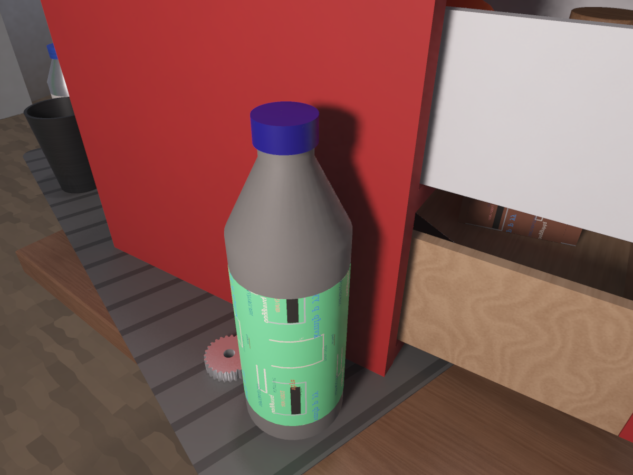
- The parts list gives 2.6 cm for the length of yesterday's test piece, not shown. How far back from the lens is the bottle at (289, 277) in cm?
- 22 cm
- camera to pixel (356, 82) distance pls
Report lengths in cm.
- 23 cm
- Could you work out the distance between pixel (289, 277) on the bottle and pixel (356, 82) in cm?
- 10 cm
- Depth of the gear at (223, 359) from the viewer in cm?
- 33 cm
